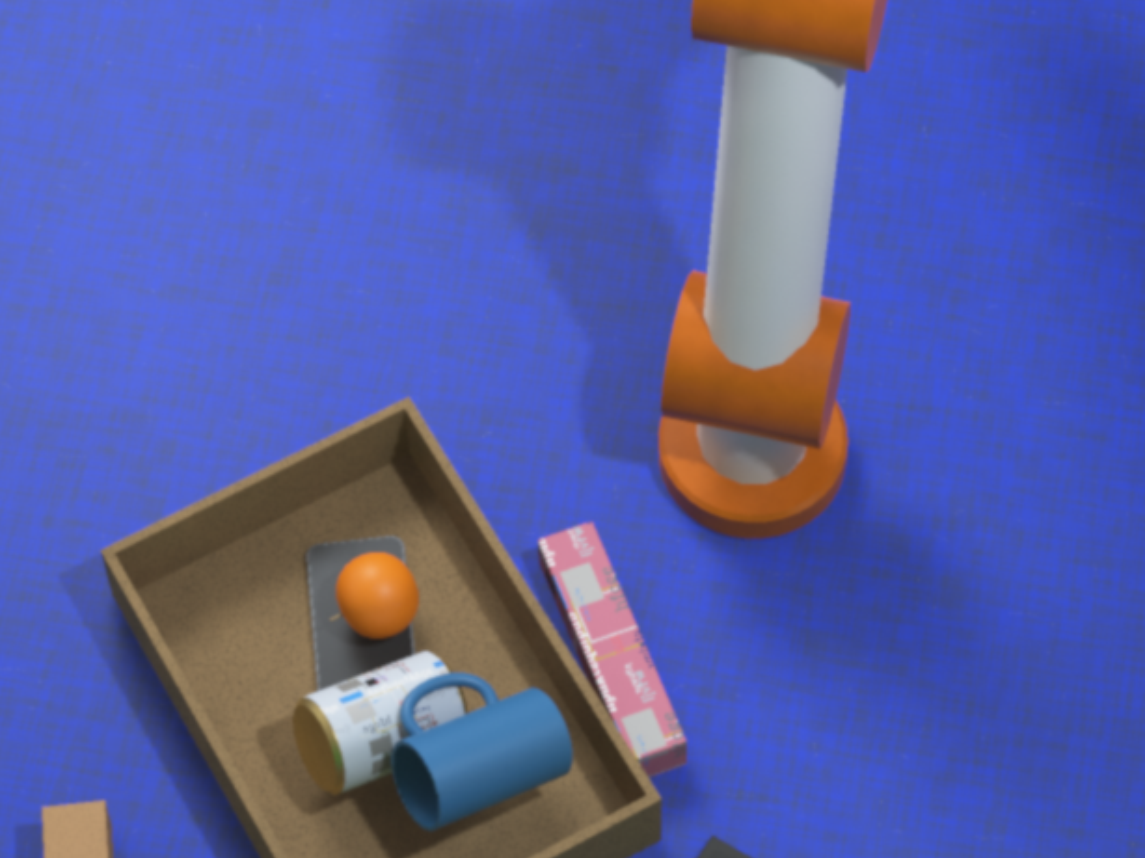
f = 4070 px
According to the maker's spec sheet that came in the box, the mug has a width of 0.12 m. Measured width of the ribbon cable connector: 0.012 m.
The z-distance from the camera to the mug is 2.77 m.
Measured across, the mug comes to 0.12 m.
